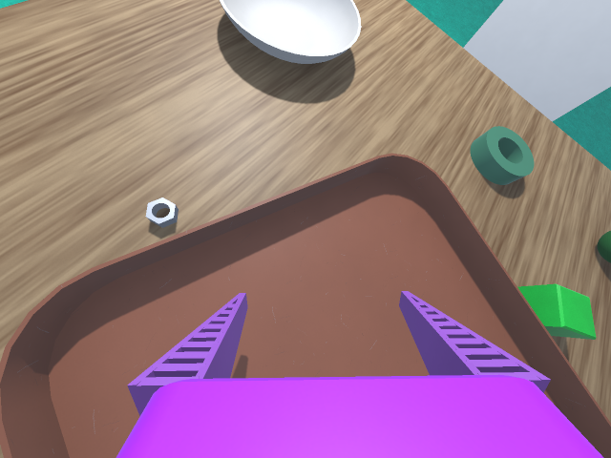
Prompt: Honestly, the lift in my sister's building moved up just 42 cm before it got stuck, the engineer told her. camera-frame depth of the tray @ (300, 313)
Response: 15.9 cm.

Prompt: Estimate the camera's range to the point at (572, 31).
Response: 79.3 cm.

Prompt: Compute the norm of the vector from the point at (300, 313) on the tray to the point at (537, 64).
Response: 133.6 cm.

